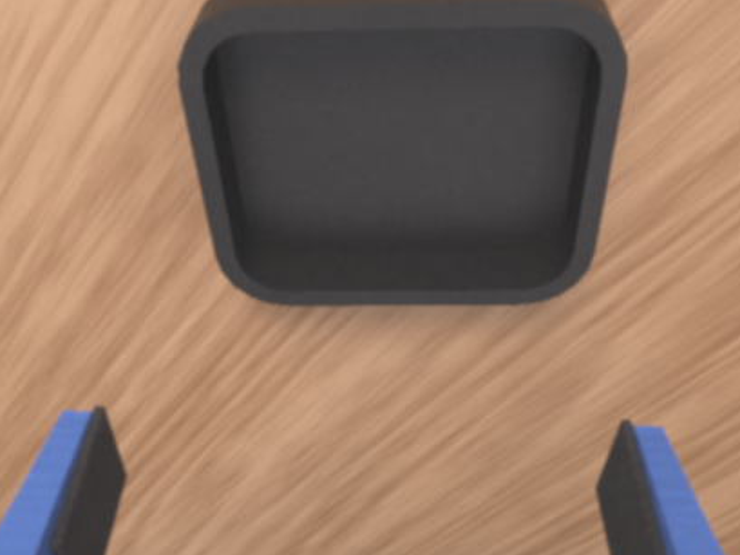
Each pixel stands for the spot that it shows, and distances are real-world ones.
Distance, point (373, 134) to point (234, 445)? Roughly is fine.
about 14 cm

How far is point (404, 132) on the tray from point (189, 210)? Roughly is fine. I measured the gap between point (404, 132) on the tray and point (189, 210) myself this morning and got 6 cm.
6 cm

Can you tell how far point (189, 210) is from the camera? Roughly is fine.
about 21 cm

